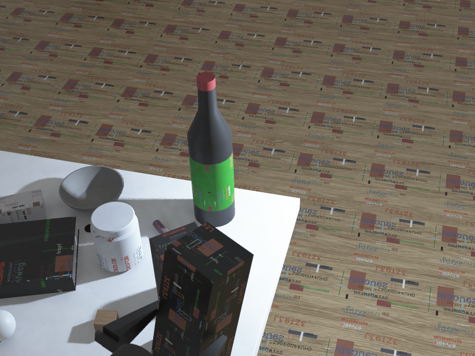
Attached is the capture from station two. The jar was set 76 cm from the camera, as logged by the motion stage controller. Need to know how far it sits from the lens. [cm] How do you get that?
Depth = 76.0 cm (given)
Answer: 76.0 cm
